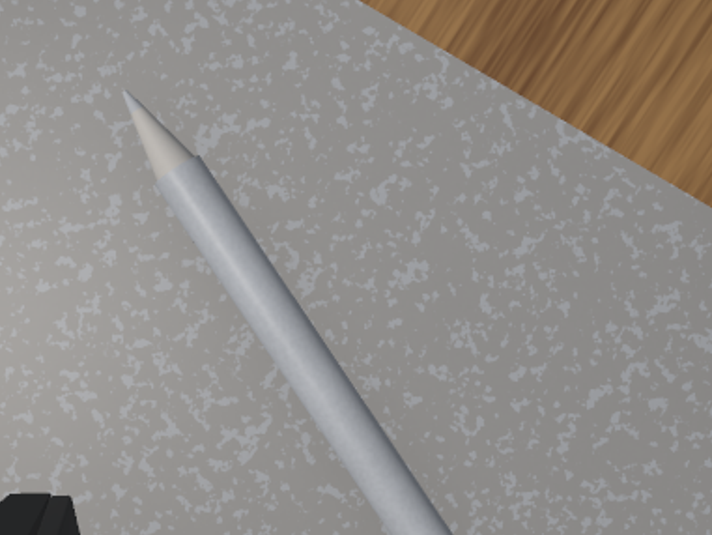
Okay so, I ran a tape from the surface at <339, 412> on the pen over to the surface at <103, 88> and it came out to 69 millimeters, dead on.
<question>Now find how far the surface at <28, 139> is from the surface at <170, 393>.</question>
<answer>51 millimeters.</answer>
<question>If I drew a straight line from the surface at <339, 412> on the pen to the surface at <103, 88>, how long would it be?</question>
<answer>69 millimeters.</answer>
